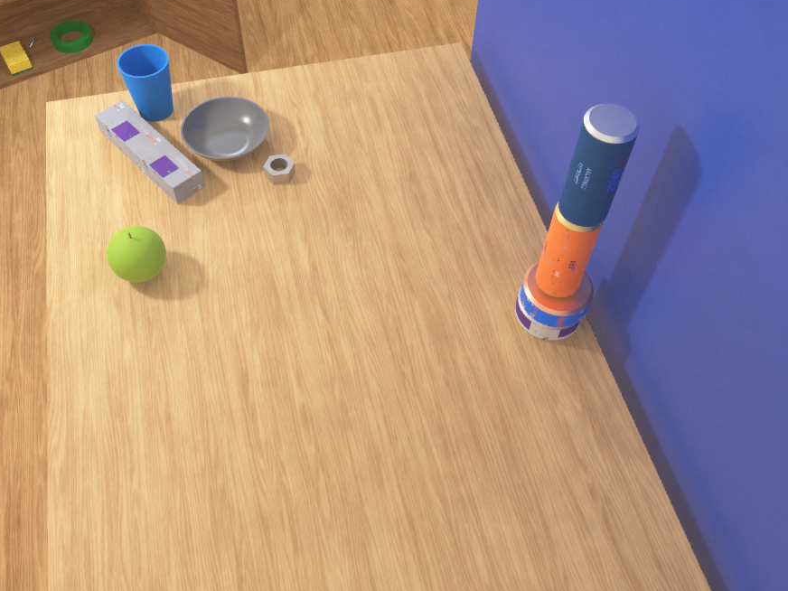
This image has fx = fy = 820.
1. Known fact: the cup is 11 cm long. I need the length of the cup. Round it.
11 cm.
